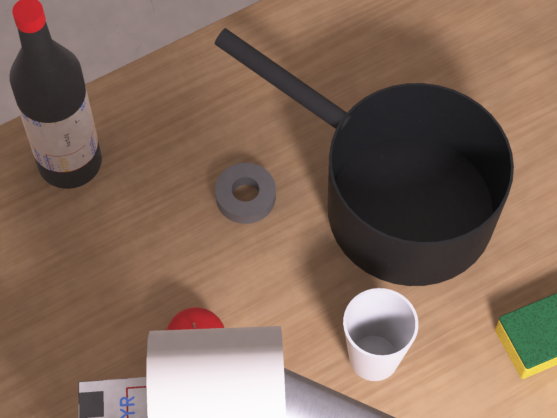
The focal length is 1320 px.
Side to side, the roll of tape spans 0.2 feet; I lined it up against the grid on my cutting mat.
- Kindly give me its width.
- 0.2 feet
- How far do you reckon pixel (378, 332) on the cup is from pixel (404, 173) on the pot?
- 0.6 feet
